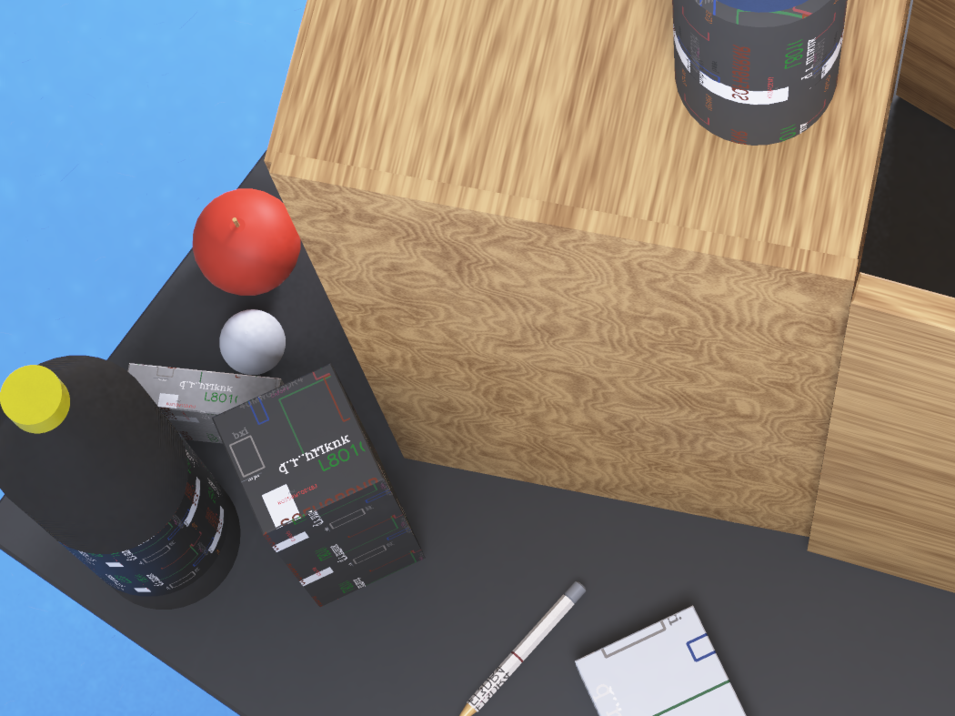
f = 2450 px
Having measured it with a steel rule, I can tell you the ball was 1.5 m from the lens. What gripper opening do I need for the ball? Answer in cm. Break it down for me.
Distance = 150.0 cm (your figure)
Opposite edges: (219, 342), (285, 342)
Apparent size = 285 − 219 = 66 px
True size = distance × apparent size / focal length = 150.0 × 66 / 2450 = 4.0 cm
